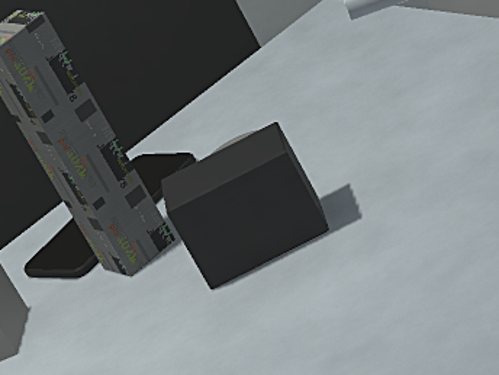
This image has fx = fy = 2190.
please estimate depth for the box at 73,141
5.2 feet.
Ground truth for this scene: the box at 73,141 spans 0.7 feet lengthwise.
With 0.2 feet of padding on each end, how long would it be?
1.1 feet.
